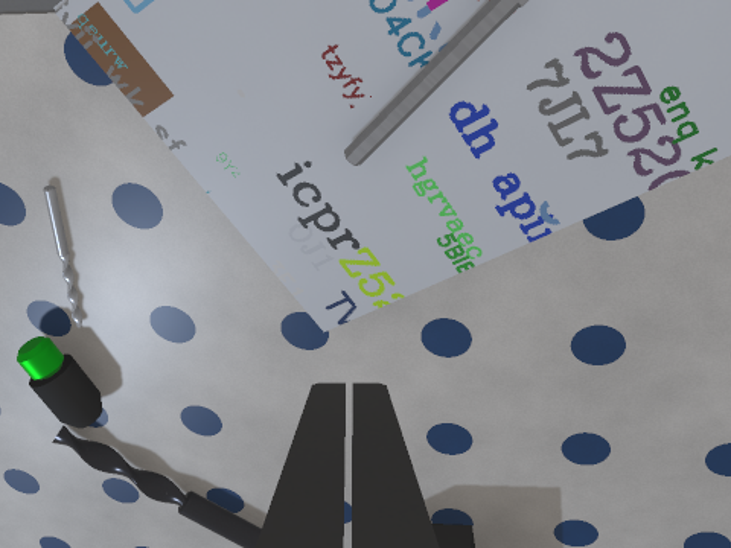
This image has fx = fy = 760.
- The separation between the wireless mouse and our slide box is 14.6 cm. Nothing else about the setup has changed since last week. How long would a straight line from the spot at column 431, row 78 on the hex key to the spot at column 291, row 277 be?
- 8.4 cm.
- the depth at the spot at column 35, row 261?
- 29.3 cm.
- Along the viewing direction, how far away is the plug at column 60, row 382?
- 30.8 cm.
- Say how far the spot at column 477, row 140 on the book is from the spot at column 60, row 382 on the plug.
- 20 cm.
